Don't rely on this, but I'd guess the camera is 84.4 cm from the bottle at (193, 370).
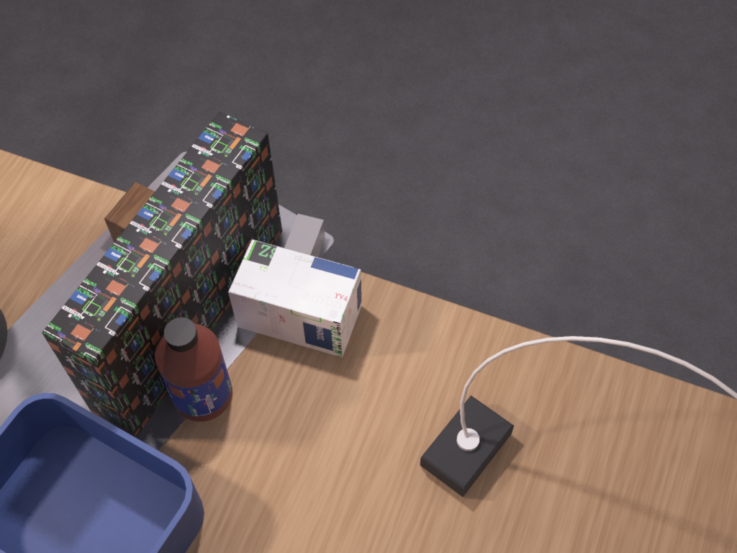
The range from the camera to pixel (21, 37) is 246.9 cm.
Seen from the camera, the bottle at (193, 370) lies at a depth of 96.8 cm.
